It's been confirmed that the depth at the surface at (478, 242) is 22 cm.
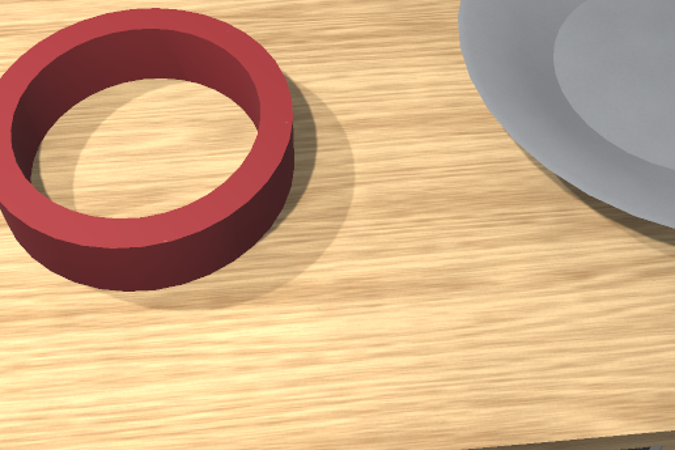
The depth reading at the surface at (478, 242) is 22 cm.
